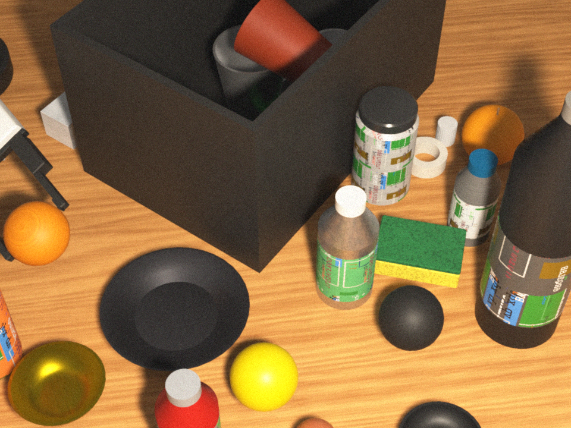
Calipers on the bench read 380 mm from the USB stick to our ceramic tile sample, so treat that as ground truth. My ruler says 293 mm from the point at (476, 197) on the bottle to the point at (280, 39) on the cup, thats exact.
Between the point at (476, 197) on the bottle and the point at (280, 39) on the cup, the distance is 293 mm.
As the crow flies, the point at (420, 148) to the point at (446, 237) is 166 mm.
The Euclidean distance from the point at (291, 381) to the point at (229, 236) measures 208 mm.
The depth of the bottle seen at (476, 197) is 1094 mm.
